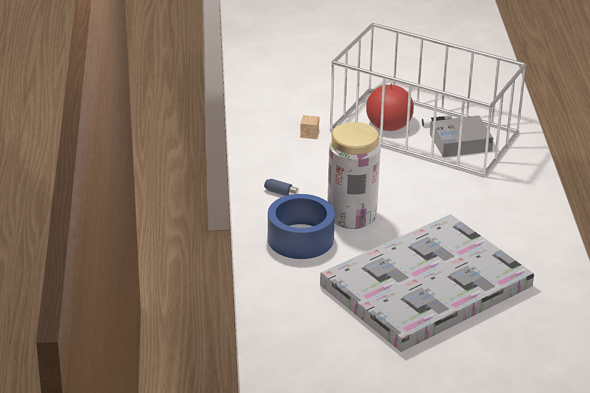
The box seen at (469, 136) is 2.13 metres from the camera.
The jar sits 1.93 metres from the camera.
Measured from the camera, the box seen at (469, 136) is 2.13 metres away.
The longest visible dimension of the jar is 0.14 metres.
